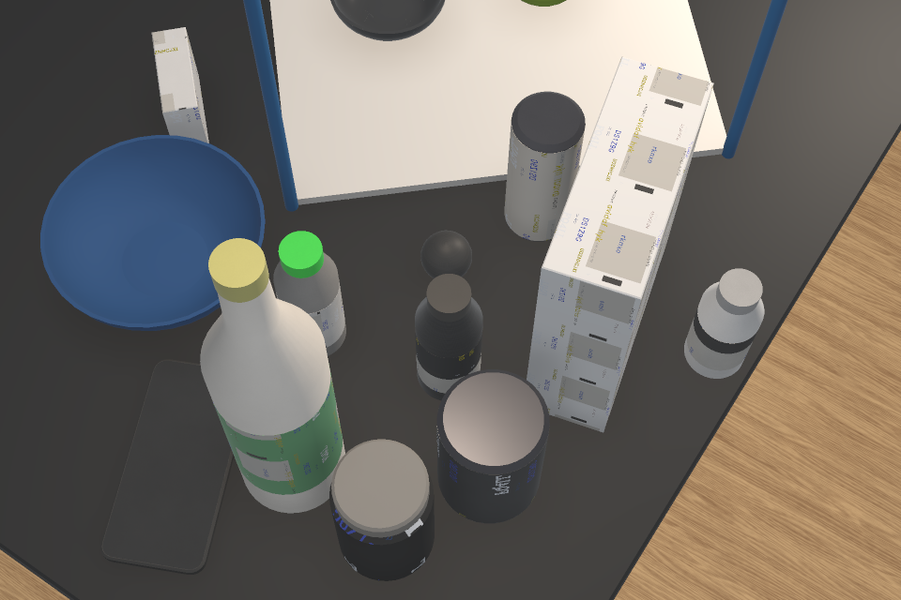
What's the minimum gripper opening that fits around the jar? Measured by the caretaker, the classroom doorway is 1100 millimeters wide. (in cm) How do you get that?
Depth ≈ 85.3 cm
Endpoints: (331, 510), (434, 510)
Apparent size = 434 - 331 = 103 px
Focal length ≈ 1330 px
True size = depth × apparent size / focal length = 85.3 × 103 / 1330 = 6.6 cm
